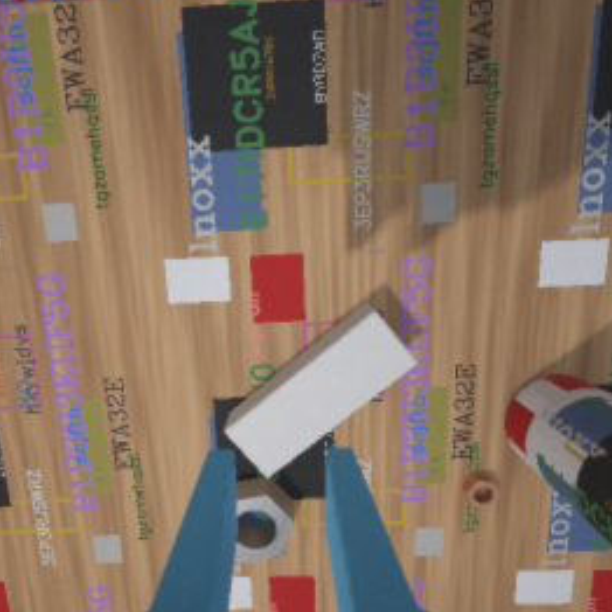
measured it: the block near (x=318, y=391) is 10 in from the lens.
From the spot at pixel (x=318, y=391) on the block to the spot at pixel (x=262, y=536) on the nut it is 4 in.
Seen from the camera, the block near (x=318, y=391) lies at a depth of 10 in.
